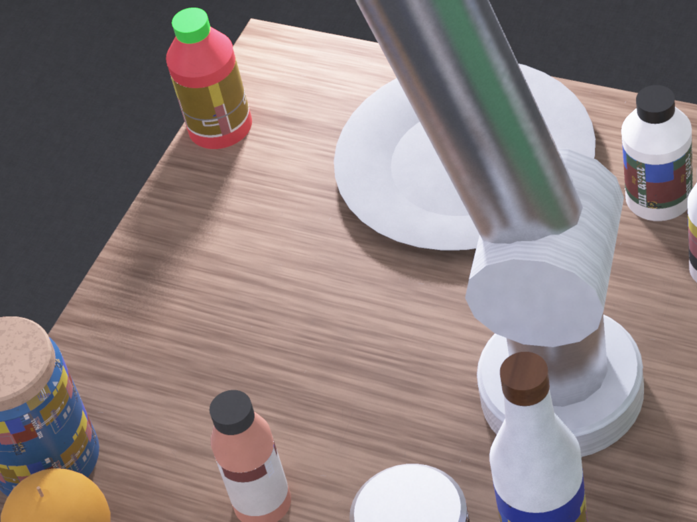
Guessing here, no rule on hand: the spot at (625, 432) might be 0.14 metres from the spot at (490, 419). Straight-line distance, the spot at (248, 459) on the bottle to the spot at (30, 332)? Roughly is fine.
about 0.19 metres

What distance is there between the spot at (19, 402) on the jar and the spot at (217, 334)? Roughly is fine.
about 0.22 metres

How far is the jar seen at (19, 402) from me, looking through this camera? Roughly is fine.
about 1.36 metres

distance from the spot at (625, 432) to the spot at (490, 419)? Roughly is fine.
about 0.1 metres

